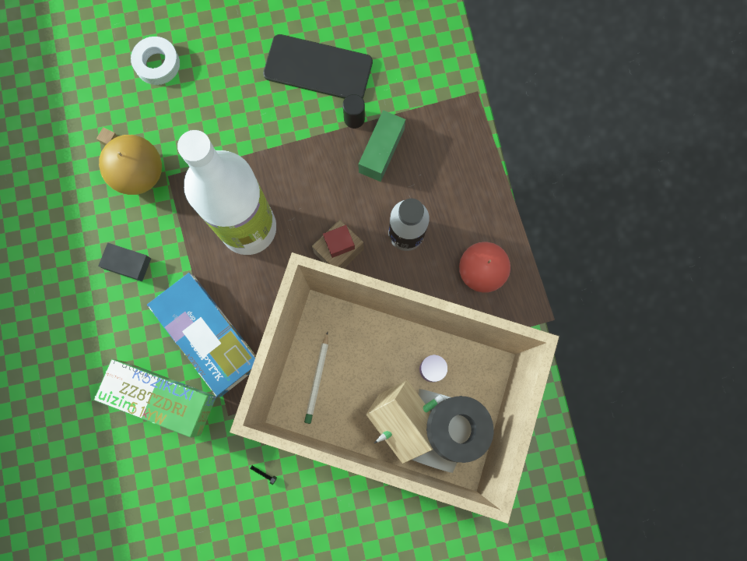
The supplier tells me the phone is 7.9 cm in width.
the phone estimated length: 16.6 cm
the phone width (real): 7.9 cm
